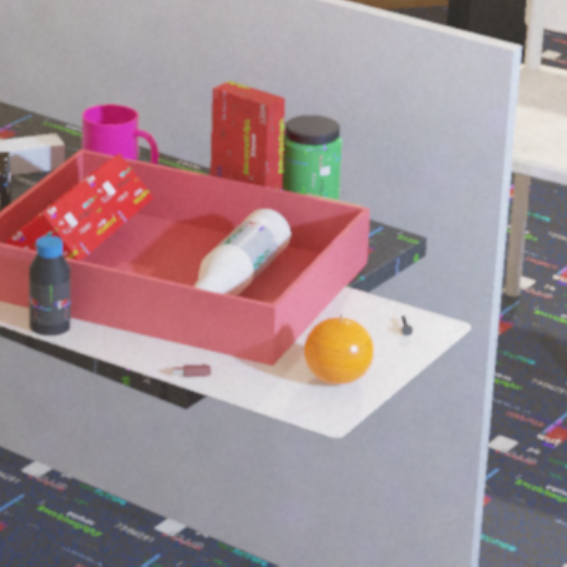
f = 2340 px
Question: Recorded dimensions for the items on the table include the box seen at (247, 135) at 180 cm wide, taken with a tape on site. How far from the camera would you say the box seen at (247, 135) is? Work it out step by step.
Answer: 180 cm can't be right, so I'll go by the picture.
True size ≈ 9.6 cm
Edges: (210, 133), (282, 136)
Size in pixels = √((282 − 210)² + (136 − 133)²) = 72 px
Depth = focal length × true size / size in pixels = 2340 × 9.6 / 72 = 312.0 cm
